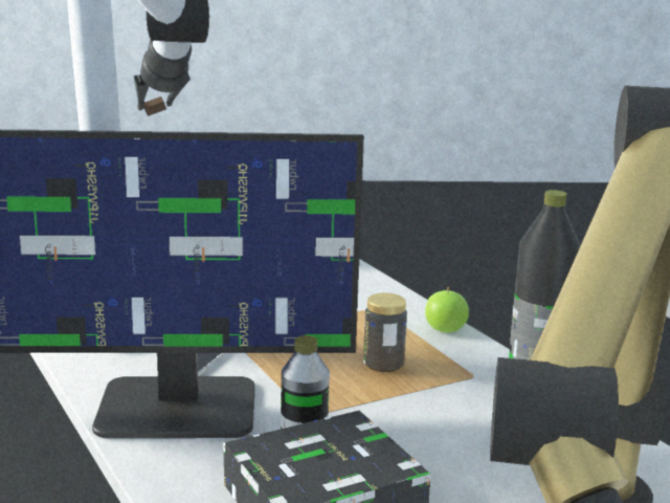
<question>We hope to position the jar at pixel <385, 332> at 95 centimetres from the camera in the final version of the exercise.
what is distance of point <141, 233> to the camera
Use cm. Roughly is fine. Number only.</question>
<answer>130</answer>
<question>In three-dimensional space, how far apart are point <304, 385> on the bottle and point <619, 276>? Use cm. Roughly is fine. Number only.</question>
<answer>54</answer>
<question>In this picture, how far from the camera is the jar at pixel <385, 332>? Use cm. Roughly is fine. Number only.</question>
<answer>149</answer>
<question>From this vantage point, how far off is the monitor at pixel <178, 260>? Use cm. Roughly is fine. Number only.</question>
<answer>132</answer>
